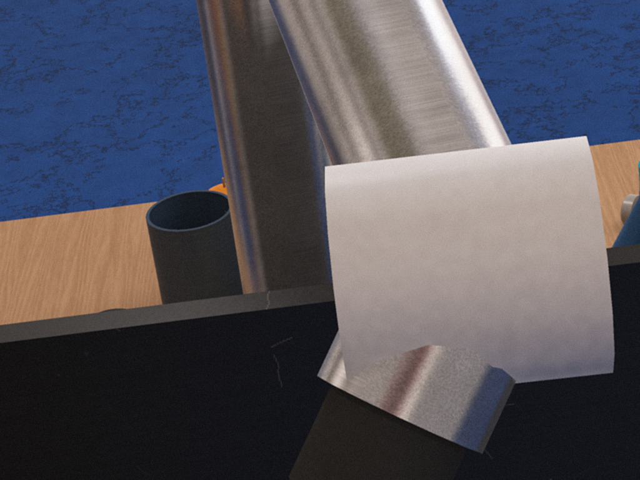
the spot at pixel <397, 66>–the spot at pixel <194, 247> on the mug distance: 93.1cm
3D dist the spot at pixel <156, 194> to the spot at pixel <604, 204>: 211.3cm
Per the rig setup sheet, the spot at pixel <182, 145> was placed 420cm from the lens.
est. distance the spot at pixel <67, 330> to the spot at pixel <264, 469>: 13.9cm
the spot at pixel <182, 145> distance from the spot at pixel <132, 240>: 215.8cm
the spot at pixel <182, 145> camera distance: 420cm
